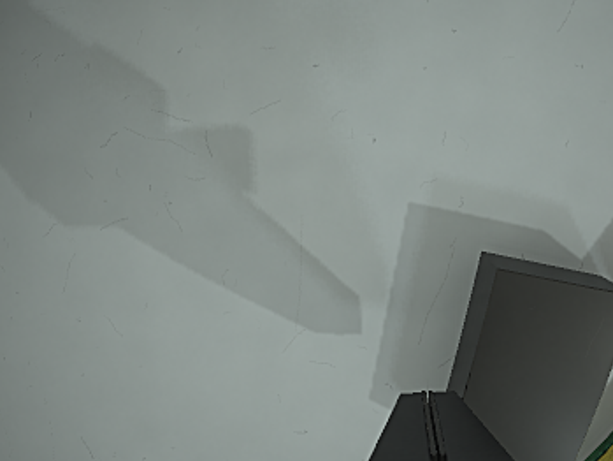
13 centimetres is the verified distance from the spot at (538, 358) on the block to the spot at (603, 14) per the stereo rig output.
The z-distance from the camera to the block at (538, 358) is 11.7 centimetres.
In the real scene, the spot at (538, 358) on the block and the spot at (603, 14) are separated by 13 centimetres, point to point.
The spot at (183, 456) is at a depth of 18.9 centimetres.
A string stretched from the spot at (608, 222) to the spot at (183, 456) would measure 21.6 centimetres.
